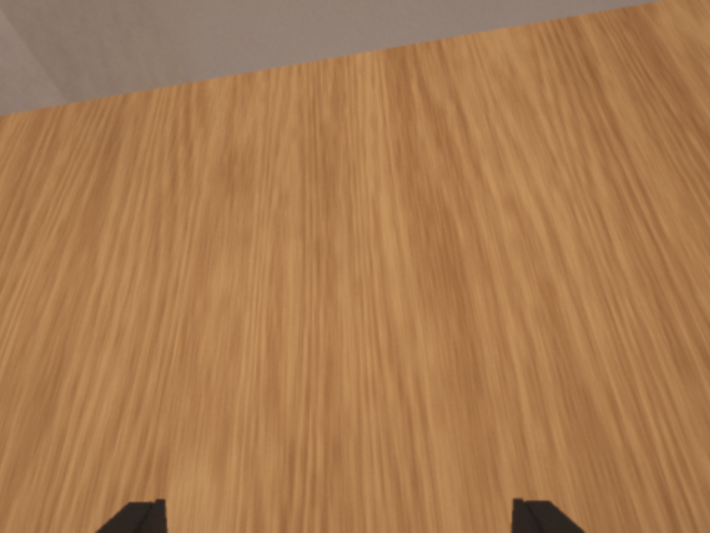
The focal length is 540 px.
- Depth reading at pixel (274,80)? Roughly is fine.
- I'd estimate 12 inches.
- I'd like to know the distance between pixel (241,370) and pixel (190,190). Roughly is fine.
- My estimate is 4 inches.
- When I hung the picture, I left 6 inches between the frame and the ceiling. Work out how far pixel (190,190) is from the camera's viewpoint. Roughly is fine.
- Pixel (190,190) sits about 10 inches away.
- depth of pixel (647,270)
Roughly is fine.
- Close to 8 inches.
